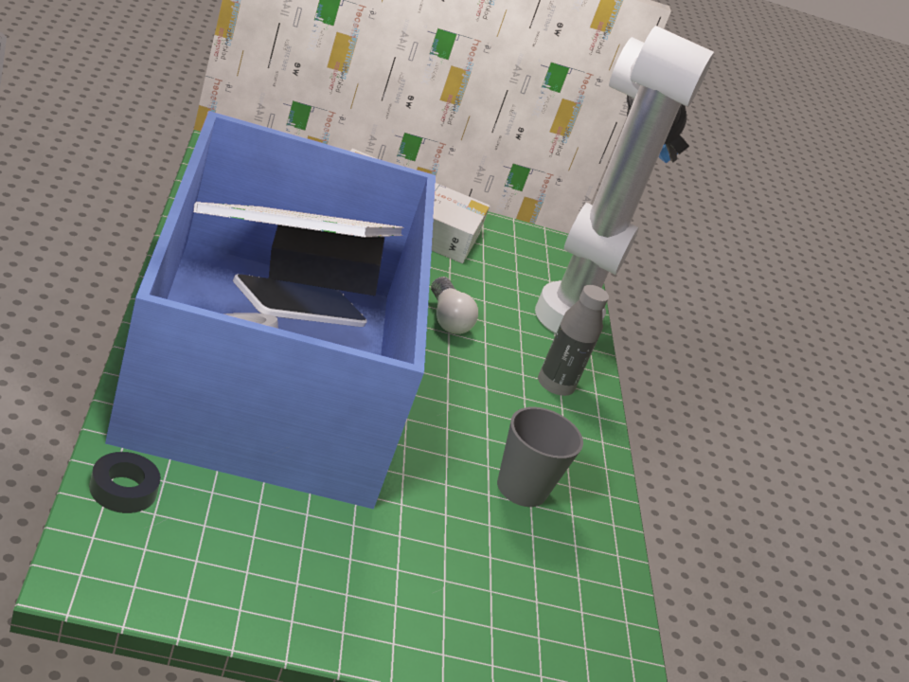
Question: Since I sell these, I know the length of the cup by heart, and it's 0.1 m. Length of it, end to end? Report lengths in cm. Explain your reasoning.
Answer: True size = 10.0 cm (as stated)
Answer: 10.0 cm
